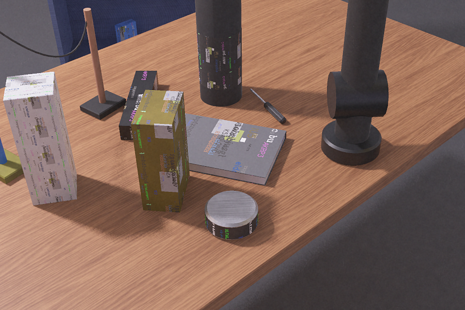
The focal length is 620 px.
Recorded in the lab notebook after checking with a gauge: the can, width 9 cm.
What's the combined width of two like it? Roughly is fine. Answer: 18 cm
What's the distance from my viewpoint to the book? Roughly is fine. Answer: ~124 cm
